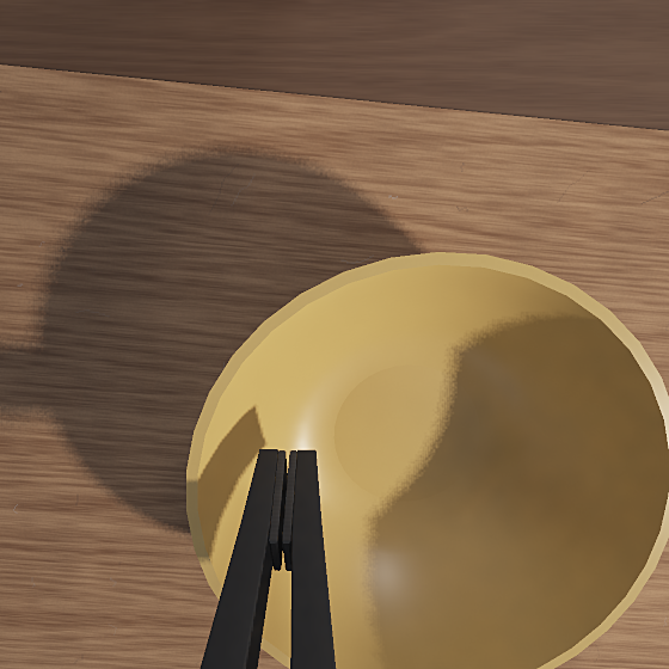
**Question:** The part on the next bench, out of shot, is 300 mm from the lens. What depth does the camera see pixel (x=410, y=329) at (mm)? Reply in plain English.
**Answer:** In camera coordinates, pixel (x=410, y=329) has a depth of 150 mm.

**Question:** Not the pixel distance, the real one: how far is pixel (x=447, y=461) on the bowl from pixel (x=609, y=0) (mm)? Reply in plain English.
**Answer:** The distance from pixel (x=447, y=461) on the bowl to pixel (x=609, y=0) is 156 mm.

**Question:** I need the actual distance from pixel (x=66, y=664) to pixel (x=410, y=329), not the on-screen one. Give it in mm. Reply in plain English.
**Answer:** The vector from pixel (x=66, y=664) to pixel (x=410, y=329) has a length of 193 mm.

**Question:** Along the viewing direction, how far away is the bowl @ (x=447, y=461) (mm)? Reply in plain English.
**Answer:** The z-distance from the camera to the bowl @ (x=447, y=461) is 165 mm.

